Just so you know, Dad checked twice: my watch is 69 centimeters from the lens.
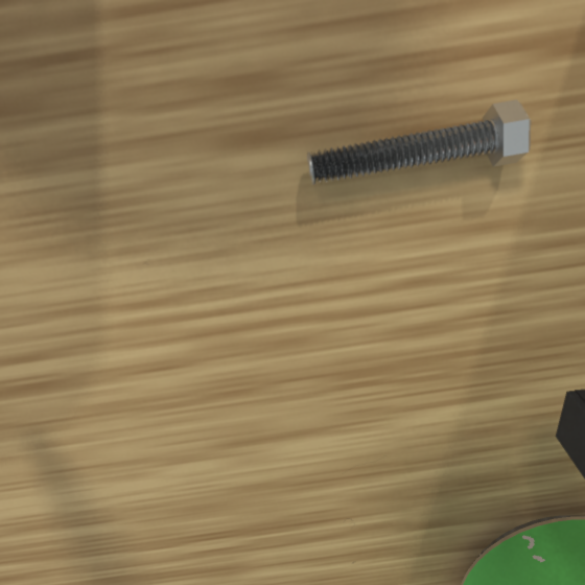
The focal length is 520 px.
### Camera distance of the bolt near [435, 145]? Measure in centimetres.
8.9 centimeters

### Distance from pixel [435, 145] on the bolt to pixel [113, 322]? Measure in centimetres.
7.2 centimeters

